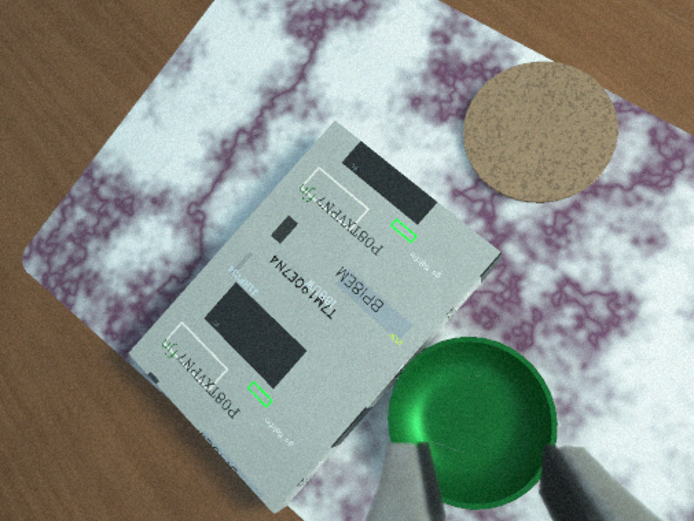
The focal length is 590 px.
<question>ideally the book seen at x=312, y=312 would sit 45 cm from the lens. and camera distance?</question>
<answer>Relative to the camera, the book seen at x=312, y=312 sits at a depth of 35.9 cm.</answer>
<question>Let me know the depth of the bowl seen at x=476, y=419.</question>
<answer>The bowl seen at x=476, y=419 is at a depth of 34.1 cm.</answer>
